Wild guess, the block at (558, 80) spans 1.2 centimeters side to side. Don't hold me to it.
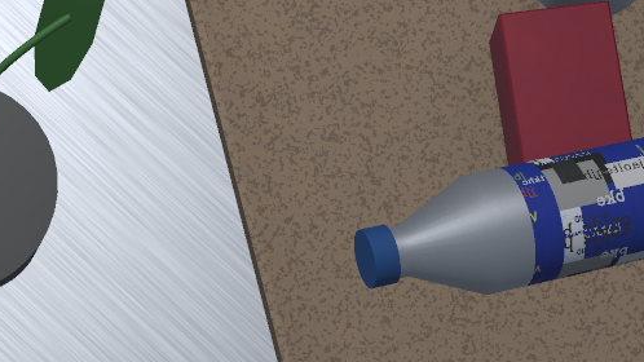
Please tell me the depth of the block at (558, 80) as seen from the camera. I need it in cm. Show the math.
Actual span ≈ 6.9 cm
Edge pixels: (496, 90), (619, 70)
Apparent span = √((619 - 496)² + (90 - 70)²) = 125 px
Focal length ≈ 2400 px
Distance from the camera = focal length × actual span / apparent span = 2400 × 6.9 / 125 = 132.5 cm
